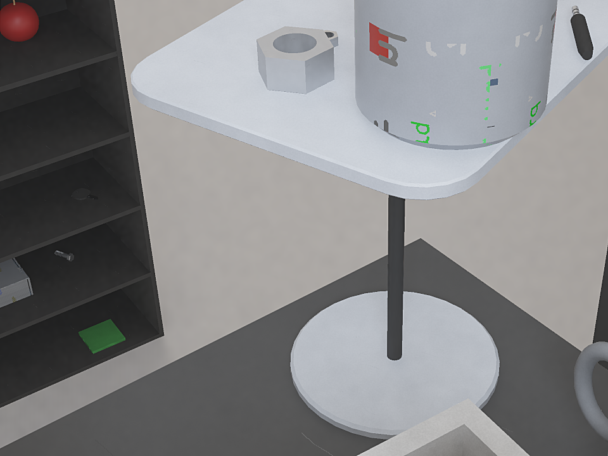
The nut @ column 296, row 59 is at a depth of 19.6 inches.
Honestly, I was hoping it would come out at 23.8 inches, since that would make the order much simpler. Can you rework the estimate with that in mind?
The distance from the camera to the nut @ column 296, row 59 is 19.6 inches.
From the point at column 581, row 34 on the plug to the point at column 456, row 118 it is 4.7 inches.
